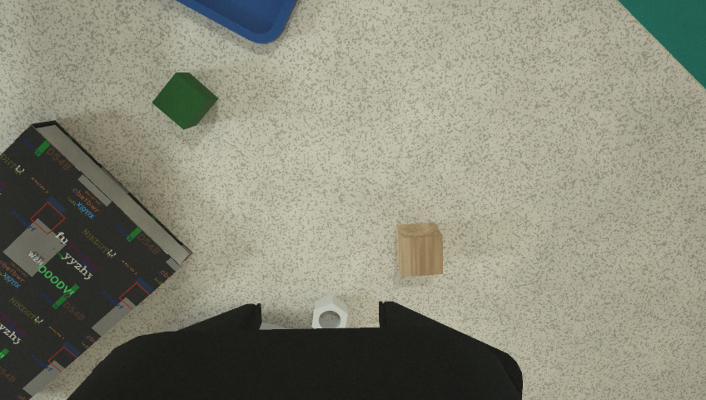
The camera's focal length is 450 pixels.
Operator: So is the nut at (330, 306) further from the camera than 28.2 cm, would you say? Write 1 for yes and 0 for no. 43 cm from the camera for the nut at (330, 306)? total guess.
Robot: 1
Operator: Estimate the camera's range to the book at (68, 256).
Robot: 31.2 cm
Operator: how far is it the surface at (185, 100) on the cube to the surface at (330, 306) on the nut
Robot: 17.7 cm
